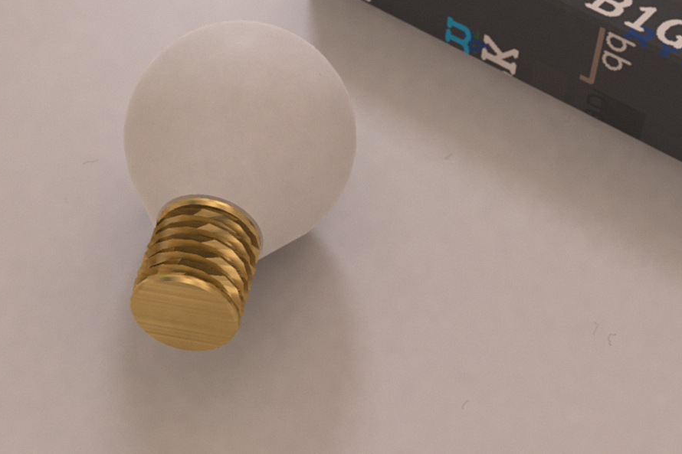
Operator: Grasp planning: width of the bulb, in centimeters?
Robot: Around 3.4 centimetres
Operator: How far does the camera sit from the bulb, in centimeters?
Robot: Around 23.6 centimetres
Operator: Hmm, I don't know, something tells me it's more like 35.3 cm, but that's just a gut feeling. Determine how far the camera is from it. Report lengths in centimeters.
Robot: Around 23.6 centimetres
